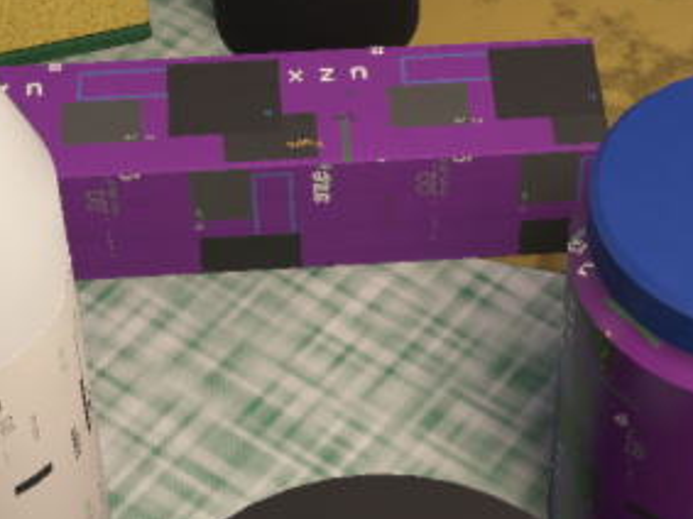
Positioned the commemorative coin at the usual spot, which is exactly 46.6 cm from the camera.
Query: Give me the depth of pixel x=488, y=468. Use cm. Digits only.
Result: 59
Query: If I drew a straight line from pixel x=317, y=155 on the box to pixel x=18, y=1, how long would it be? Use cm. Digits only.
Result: 11.3
